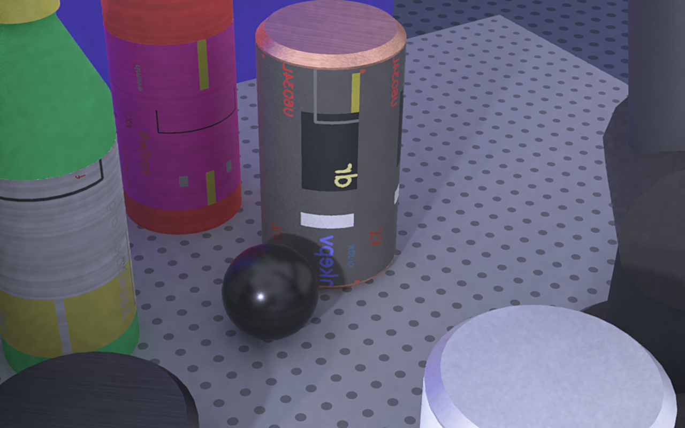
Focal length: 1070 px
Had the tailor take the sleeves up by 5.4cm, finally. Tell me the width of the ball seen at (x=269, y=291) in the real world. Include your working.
Depth ~ 46.1 cm
Edge pixels: (221, 291), (318, 291)
Apparent size = 318 - 221 = 97 px
Real size = depth * apparent size / focal length = 46.1 * 97 / 1070 = 4.2 cm
